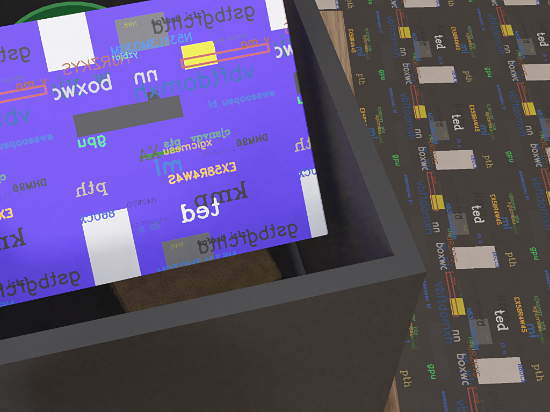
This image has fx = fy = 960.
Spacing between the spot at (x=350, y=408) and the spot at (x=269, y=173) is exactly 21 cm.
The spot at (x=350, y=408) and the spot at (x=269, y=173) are 21 cm apart.
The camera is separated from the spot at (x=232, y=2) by 68.1 cm.
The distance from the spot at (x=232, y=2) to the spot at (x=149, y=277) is 27.7 cm.
